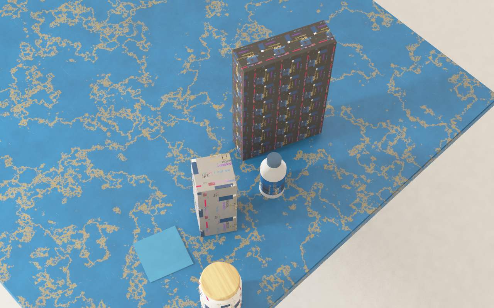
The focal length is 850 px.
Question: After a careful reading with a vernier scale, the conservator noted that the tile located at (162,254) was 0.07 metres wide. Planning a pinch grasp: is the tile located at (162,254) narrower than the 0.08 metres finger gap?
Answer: Yes.

